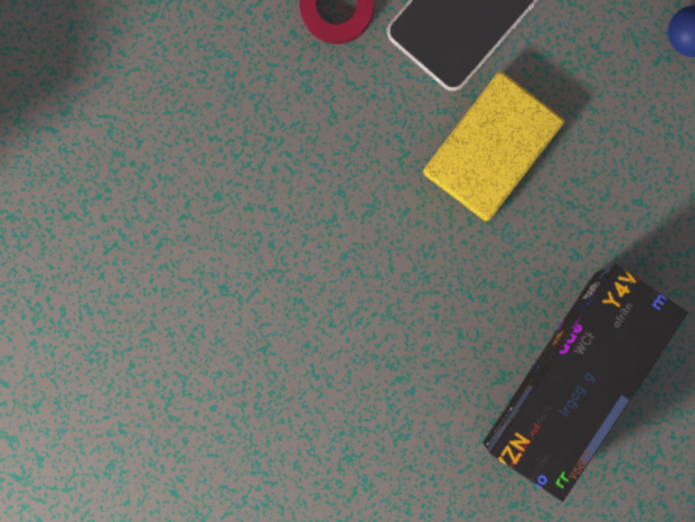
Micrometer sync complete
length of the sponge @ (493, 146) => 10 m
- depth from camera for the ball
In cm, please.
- 166 cm
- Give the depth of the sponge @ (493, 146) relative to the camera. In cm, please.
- 168 cm
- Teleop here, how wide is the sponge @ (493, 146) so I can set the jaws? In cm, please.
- 6 cm
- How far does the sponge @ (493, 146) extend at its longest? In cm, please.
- 10 m can't be right. It looks like about 10 cm.
